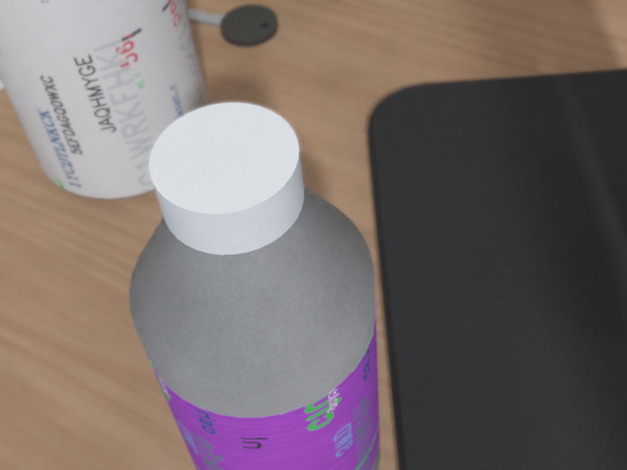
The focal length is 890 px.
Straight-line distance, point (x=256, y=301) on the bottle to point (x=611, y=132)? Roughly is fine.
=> Around 21 cm.
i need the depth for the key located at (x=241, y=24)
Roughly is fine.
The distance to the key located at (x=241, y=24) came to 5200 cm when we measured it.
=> Roughly 42 cm. The 5200 cm figure must have the wrong number or unit.
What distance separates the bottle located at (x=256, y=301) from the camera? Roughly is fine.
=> It's roughly 19 cm from the lens.
